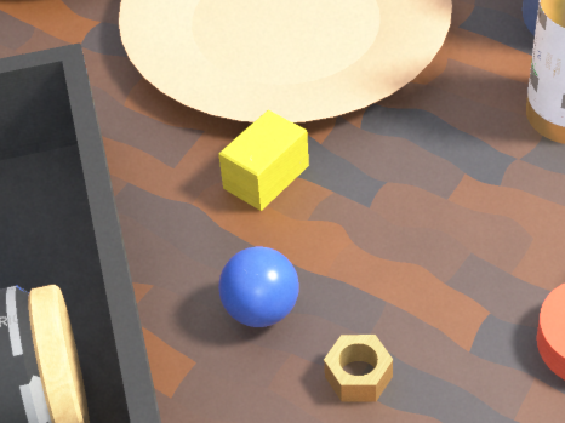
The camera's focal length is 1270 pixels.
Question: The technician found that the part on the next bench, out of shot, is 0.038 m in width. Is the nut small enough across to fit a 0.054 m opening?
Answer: yep

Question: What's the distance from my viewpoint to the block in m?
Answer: 0.757

